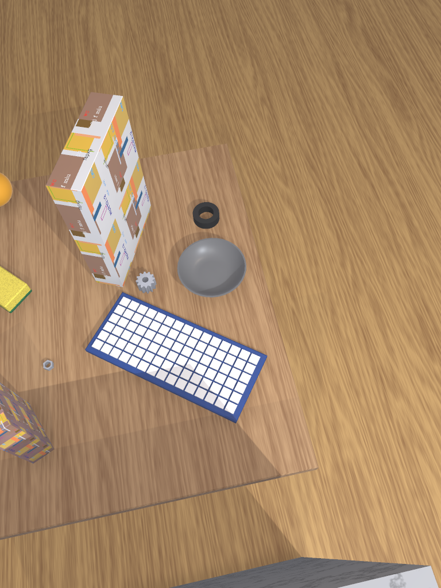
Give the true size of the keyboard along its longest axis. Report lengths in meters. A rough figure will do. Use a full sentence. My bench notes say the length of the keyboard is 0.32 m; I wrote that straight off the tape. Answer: Along its longest axis, the keyboard measures 0.32 m.
